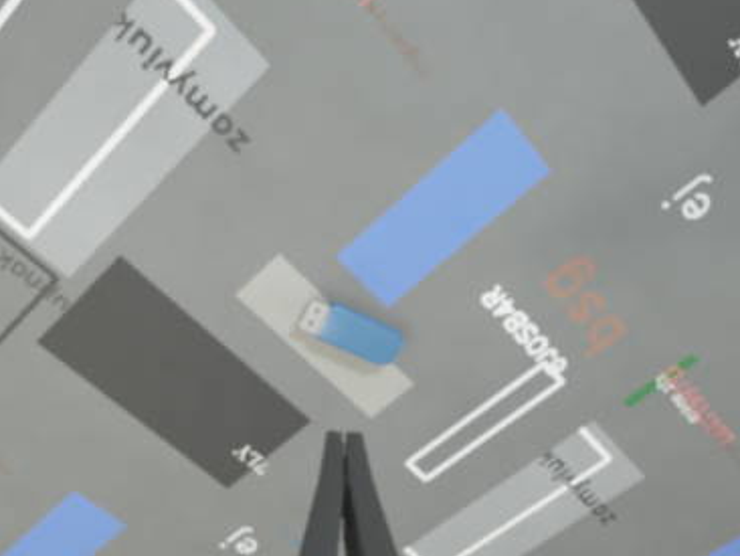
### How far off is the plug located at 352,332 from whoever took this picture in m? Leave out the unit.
0.271

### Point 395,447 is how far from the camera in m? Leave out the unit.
0.304

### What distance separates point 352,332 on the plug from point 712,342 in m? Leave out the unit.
0.163

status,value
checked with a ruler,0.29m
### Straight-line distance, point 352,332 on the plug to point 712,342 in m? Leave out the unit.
0.29

